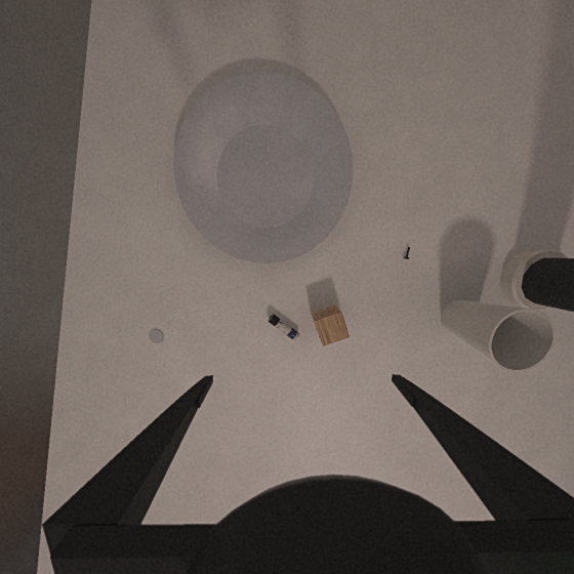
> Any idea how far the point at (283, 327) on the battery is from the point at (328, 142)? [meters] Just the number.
0.253
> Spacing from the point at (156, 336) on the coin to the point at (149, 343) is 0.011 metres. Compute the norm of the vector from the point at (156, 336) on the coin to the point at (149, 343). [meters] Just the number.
0.011
